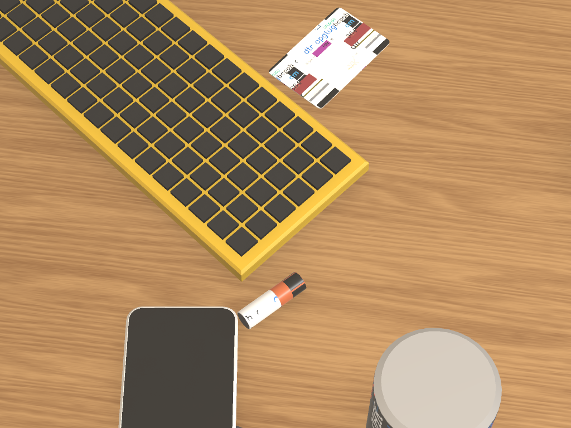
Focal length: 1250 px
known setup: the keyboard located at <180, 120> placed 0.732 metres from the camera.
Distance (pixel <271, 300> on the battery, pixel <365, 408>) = 0.076 metres
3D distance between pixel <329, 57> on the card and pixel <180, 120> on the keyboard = 0.104 metres
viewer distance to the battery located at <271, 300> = 0.674 metres
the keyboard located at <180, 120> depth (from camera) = 0.732 metres
